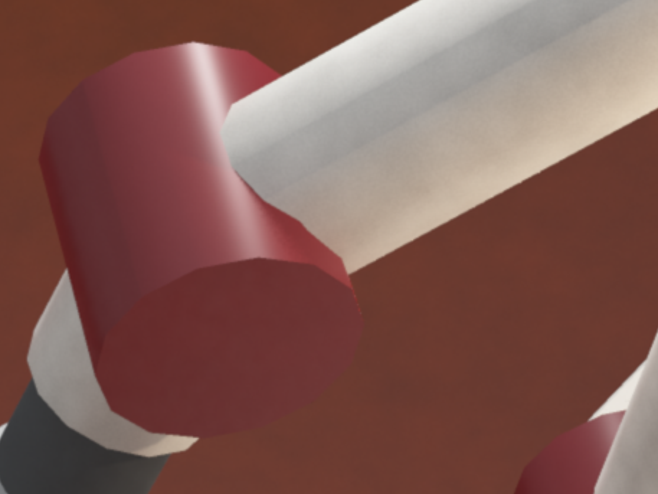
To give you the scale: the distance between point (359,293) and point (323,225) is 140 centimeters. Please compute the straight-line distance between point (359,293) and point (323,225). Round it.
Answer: 140 centimeters
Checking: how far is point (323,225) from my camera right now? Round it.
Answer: 123 centimeters
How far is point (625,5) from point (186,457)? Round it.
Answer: 137 centimeters
